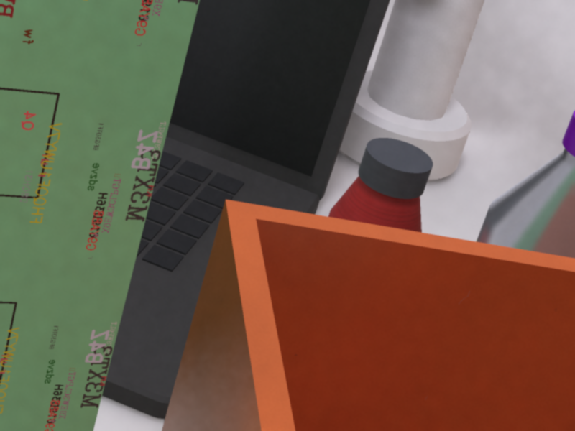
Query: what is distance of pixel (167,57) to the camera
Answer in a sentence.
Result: Its depth is about 31.8 cm.
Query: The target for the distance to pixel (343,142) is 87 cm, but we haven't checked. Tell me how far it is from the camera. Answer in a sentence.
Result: It's about 89.6 cm away.
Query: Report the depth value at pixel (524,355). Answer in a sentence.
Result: Its depth is about 49.5 cm.
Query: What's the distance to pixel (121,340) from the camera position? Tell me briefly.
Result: 65.7 cm from the camera.
